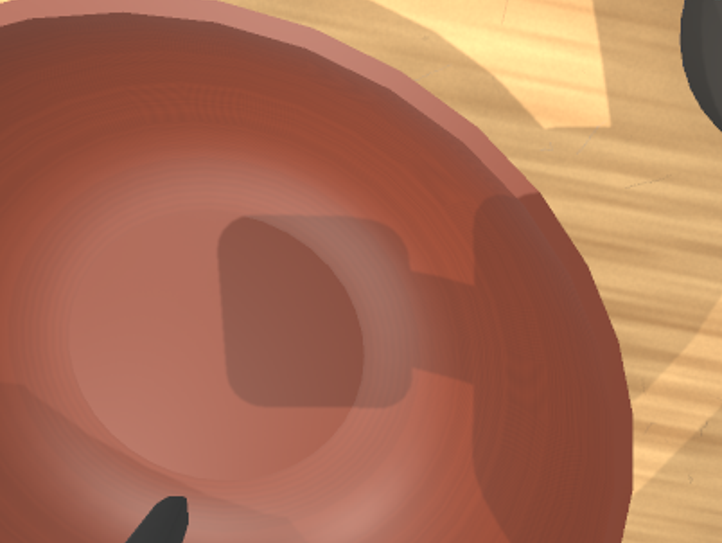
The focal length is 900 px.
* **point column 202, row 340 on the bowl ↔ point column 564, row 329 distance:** 80 mm
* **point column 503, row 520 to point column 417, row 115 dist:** 87 mm
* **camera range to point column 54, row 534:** 203 mm
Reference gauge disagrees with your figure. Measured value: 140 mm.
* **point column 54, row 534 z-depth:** 140 mm
